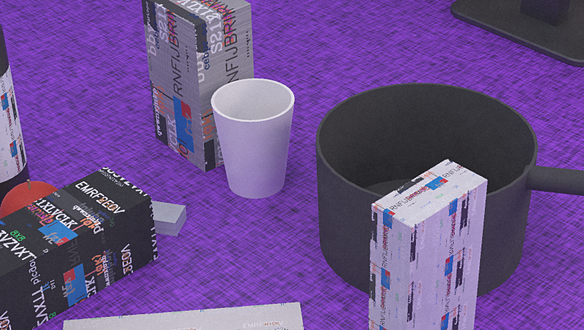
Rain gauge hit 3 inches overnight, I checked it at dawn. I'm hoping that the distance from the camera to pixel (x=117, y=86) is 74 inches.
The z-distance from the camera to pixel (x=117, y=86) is 54 inches.
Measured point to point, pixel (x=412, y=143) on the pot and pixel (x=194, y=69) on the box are 9 inches apart.
